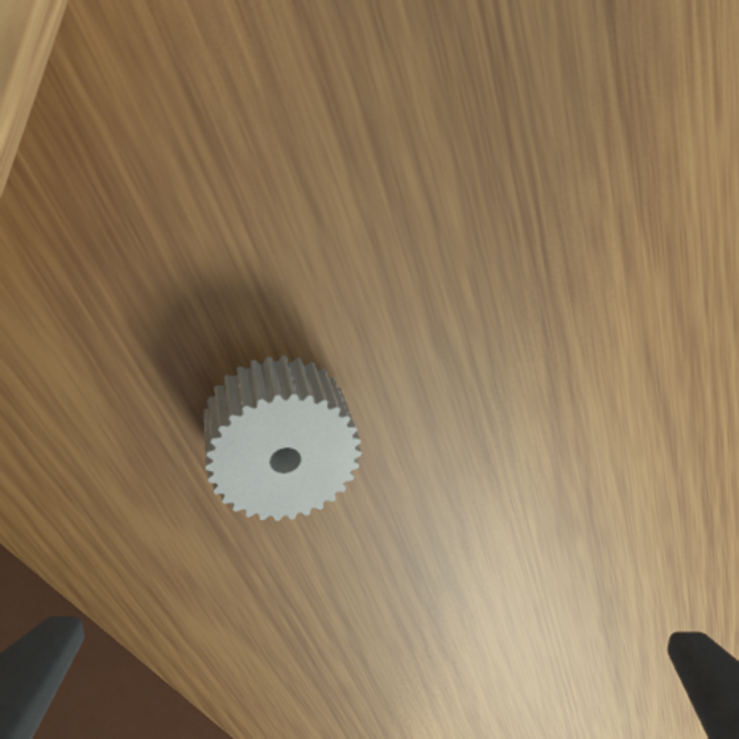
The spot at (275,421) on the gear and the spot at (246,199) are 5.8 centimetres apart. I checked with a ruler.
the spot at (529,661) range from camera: 31 centimetres.
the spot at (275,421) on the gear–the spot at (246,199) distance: 5.8 centimetres.
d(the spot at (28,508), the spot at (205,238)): 9.9 centimetres.
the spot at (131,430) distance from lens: 20.9 centimetres.
